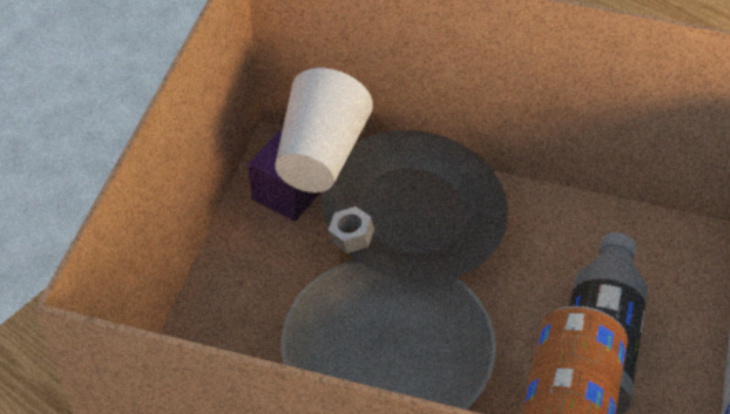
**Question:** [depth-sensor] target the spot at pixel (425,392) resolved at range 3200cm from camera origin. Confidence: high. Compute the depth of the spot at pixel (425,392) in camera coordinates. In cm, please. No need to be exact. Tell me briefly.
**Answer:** 3200cm can't be right. It looks like about 95cm.

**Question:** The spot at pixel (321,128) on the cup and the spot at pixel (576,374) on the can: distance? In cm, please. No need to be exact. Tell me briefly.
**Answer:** Estimated: 30cm.

